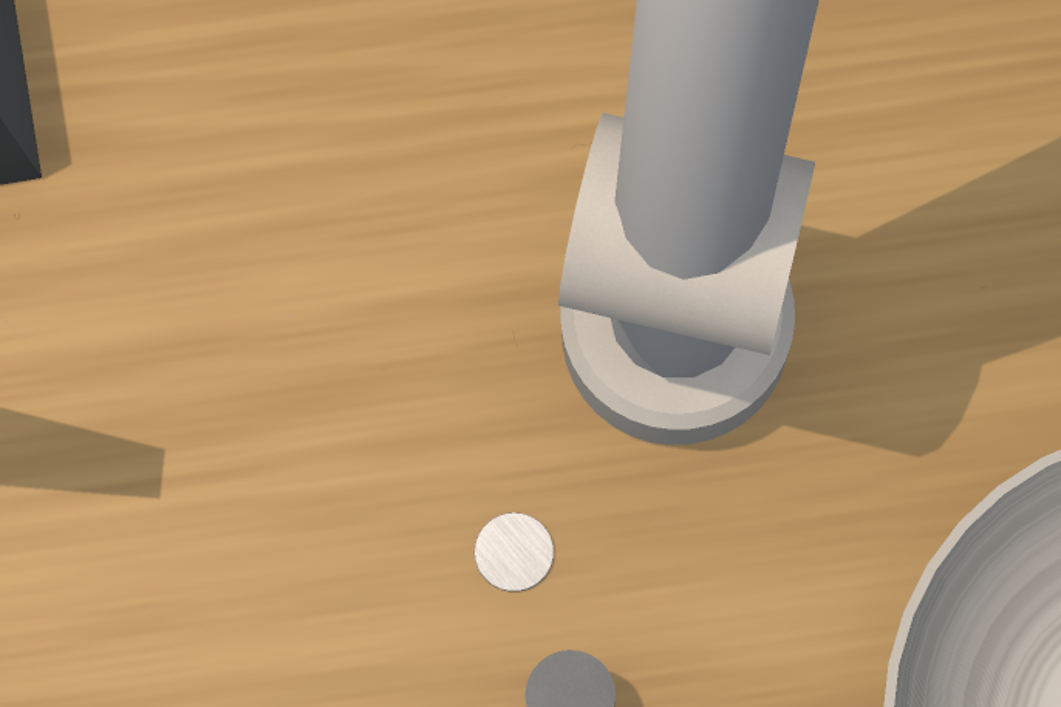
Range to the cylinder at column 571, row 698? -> 90.9 cm.
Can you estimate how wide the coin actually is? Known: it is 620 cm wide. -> About 2.4 cm, going by the photo. Is 620 cm a typo?
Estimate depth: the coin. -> 94.3 cm.
